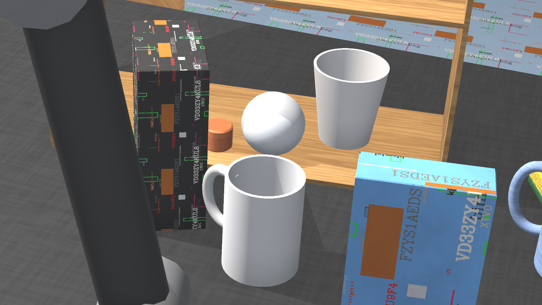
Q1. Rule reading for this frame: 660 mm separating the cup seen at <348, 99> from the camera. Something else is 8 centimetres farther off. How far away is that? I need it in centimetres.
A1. 74

